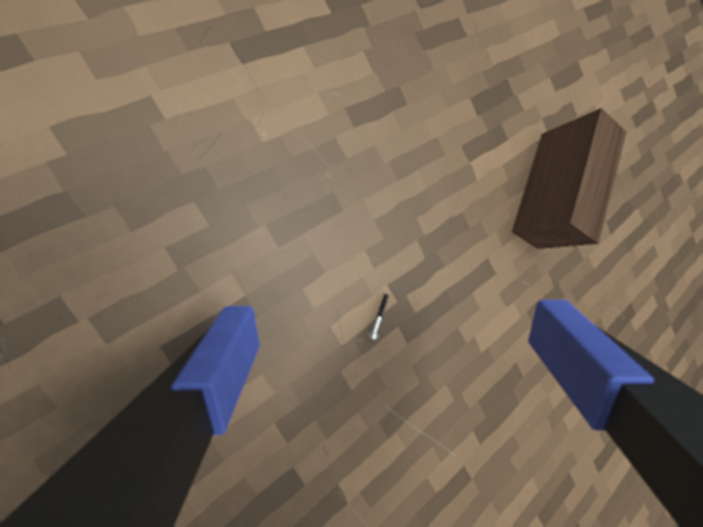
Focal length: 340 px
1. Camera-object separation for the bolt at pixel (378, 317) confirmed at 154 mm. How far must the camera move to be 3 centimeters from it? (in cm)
12.4 centimeters
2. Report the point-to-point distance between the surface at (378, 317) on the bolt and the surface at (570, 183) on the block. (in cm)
12.2 centimeters
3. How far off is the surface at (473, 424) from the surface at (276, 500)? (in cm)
10.4 centimeters
